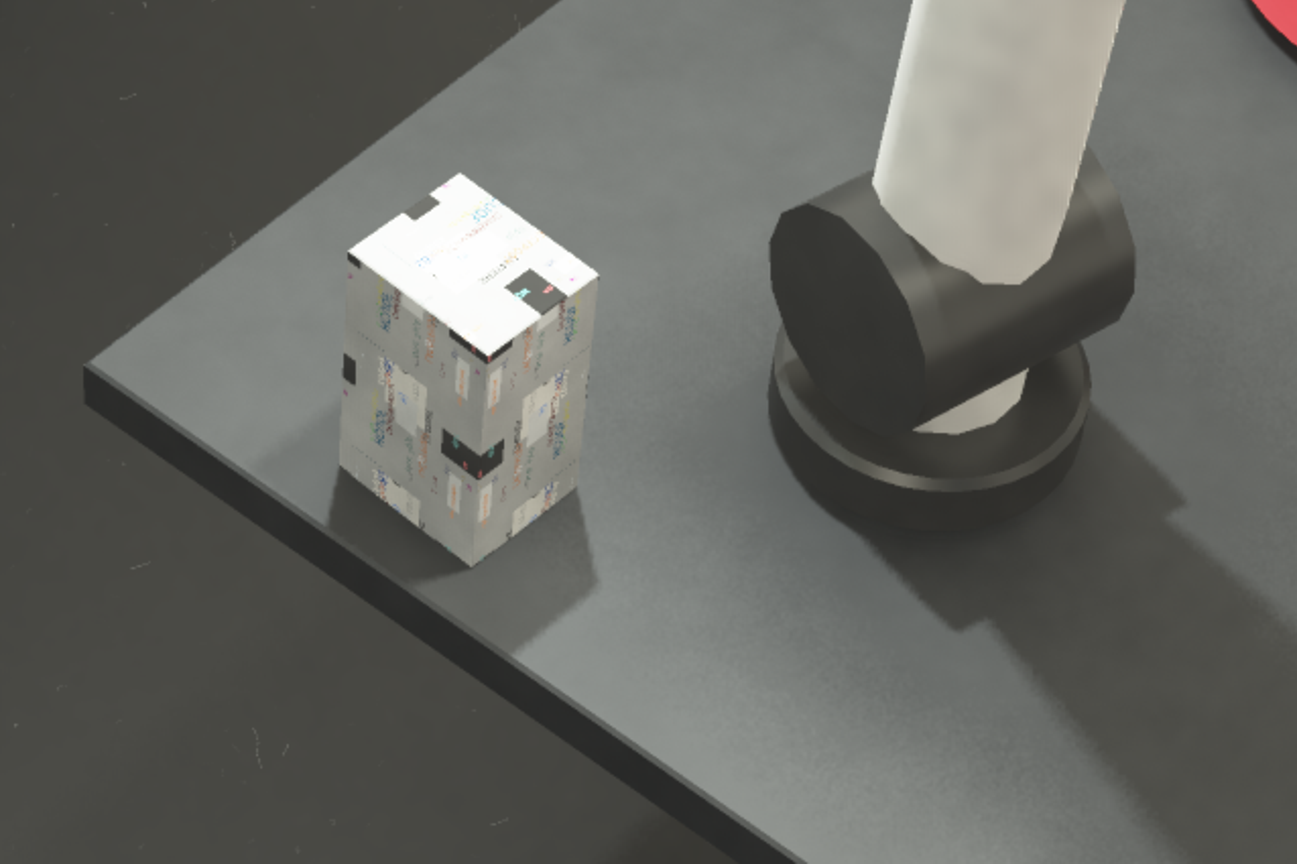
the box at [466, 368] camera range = 1.78 m.
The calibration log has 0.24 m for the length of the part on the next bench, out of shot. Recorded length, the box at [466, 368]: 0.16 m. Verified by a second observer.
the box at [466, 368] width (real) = 0.1 m.
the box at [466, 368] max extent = 0.16 m.
